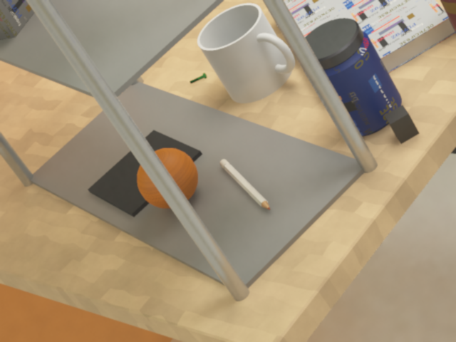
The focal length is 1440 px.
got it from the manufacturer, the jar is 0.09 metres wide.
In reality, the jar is 0.09 metres wide.
